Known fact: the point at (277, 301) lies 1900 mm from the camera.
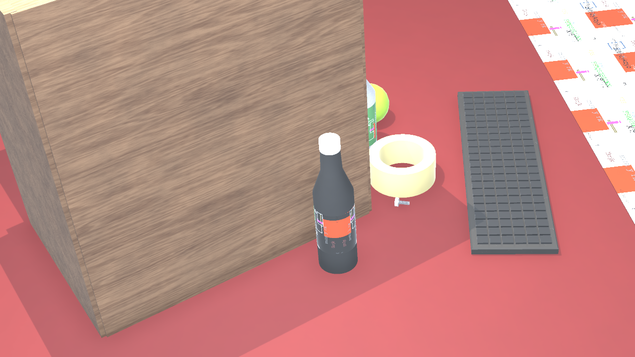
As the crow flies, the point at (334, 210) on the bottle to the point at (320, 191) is 46 mm.
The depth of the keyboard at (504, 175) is 2131 mm.
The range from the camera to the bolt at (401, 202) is 2095 mm.
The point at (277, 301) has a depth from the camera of 1900 mm.
